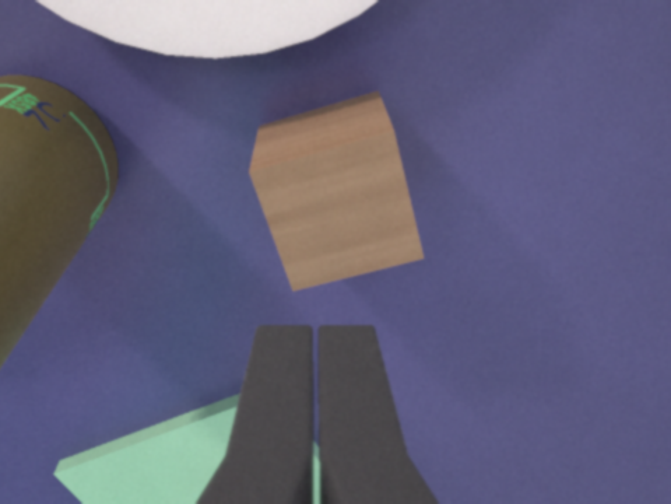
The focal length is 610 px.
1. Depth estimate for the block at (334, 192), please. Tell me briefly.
The camera is 163 mm from the block at (334, 192).
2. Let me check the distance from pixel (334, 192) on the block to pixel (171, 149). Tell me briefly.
About 64 mm, straight-line.
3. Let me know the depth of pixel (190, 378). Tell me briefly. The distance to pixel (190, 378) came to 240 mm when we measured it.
Using the given value, 240 mm.
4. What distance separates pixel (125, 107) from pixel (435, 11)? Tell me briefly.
97 mm
